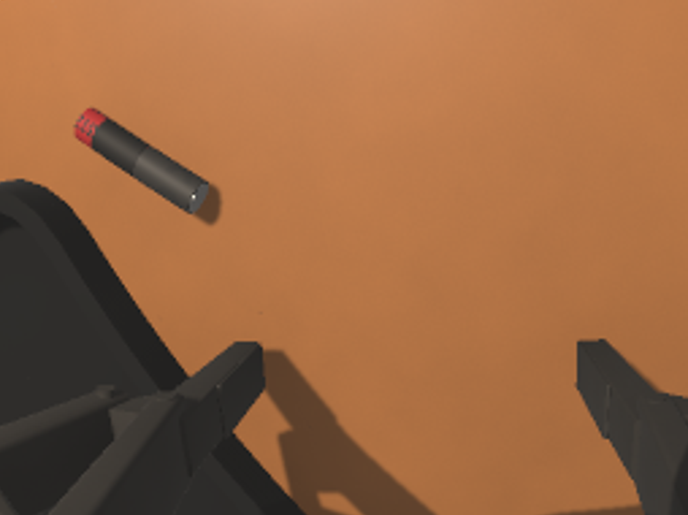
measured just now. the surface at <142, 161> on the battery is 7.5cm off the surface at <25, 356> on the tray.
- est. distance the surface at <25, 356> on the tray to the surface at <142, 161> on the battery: 7.5cm
